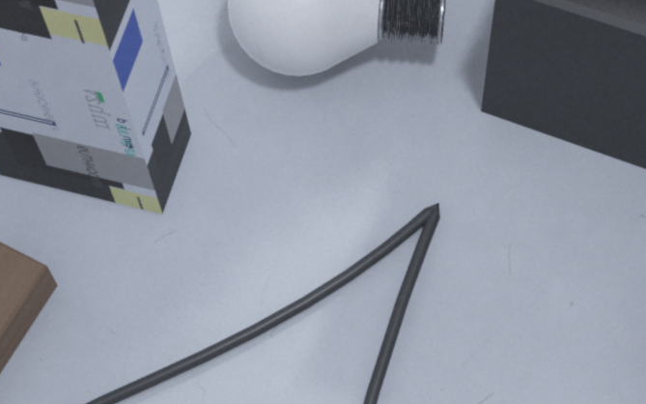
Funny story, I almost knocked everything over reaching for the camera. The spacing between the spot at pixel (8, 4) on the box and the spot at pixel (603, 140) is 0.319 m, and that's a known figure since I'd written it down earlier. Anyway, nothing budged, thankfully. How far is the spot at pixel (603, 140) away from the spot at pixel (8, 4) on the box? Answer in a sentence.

It comes to 0.319 m.

